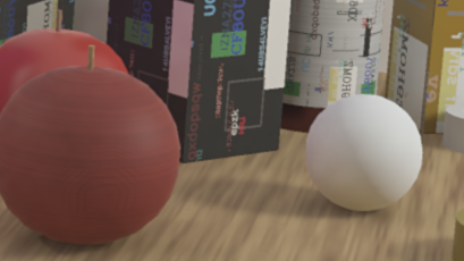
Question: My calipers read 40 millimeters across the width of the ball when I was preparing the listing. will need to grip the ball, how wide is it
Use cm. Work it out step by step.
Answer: Physical size ≈ 4.0 cm (given)
No estimate is needed, so the answer is 4.0 cm.
